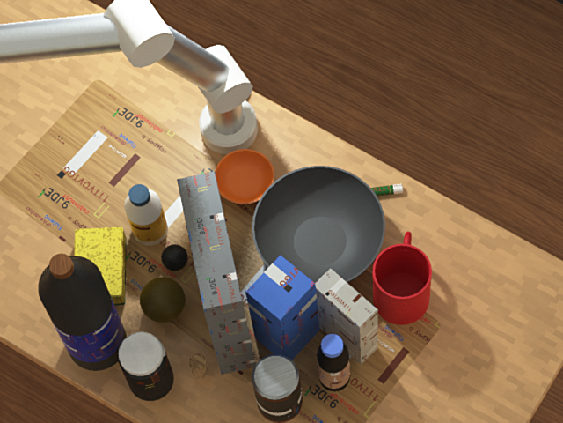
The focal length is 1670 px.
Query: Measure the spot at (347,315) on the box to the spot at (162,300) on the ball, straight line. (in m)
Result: 0.29 m
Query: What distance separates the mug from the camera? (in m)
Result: 2.49 m
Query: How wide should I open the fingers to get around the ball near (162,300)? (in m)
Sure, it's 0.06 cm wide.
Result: It looks closer to 0.06 m, so I'd double-check that 0.06 cm.
